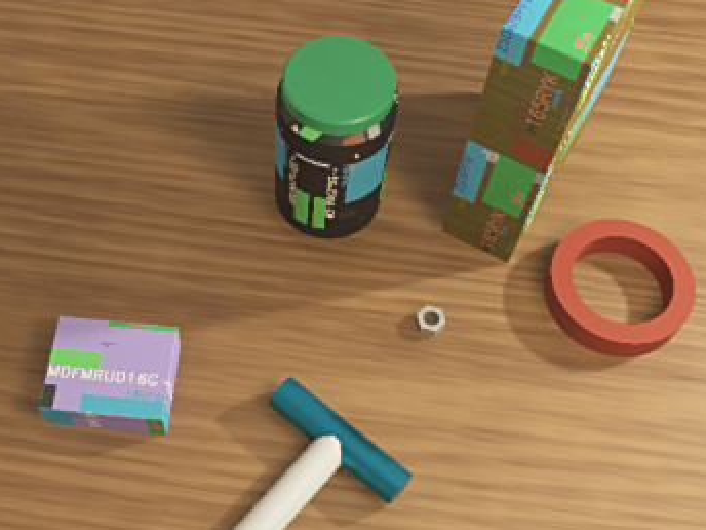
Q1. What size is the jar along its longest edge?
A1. 15.5 cm, roughly.

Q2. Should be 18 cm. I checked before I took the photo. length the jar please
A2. The answer is 18 cm.

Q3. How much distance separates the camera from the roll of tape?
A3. It's 88.9 cm away.

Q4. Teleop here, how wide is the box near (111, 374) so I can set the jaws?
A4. 10.5 cm wide.

